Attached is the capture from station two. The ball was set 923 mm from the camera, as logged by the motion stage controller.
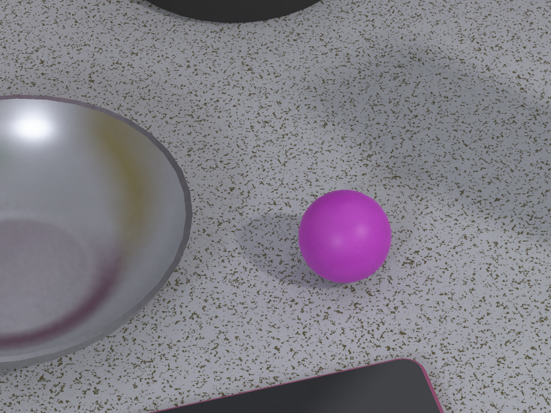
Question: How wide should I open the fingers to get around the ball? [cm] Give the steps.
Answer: Distance from the camera ≈ 92.3 cm (as stated)
Edge pixels: (298, 236), (391, 236)
Size in pixels = 391 - 298 = 93 px
Focal length ≈ 1880 px
Physical size = distance from the camera · size in pixels / focal length = 92.3 · 93 / 1880 = 4.6 cm
